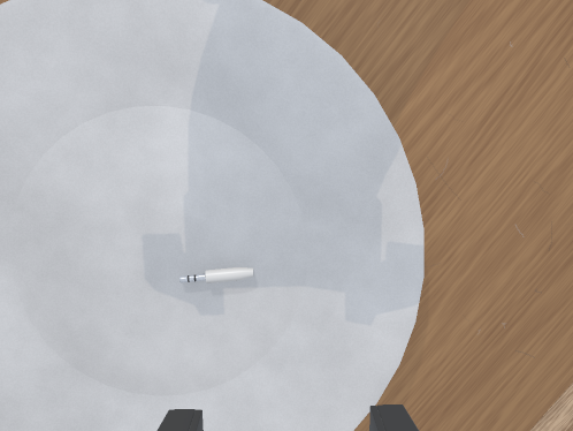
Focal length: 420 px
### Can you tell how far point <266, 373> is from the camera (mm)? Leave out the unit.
231

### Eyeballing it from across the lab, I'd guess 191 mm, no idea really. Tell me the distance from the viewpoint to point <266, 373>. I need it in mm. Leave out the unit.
231

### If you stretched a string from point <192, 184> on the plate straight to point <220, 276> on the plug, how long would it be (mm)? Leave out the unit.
49

